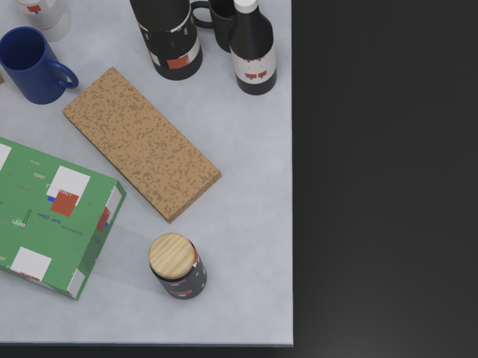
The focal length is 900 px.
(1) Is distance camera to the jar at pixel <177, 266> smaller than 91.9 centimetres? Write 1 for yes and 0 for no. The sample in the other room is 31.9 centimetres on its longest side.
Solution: 0
